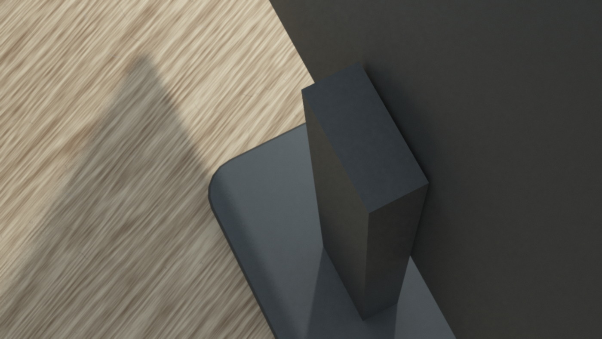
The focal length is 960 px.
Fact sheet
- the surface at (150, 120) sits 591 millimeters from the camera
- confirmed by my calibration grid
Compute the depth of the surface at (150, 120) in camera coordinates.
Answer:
591 millimeters.
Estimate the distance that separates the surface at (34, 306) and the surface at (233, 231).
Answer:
125 millimeters.
